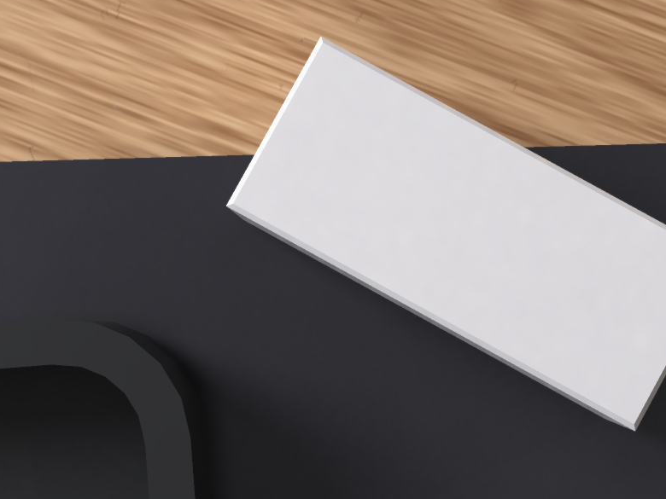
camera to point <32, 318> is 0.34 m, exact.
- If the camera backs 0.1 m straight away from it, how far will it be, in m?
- 0.44 m
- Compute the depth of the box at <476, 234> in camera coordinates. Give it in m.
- 0.297 m
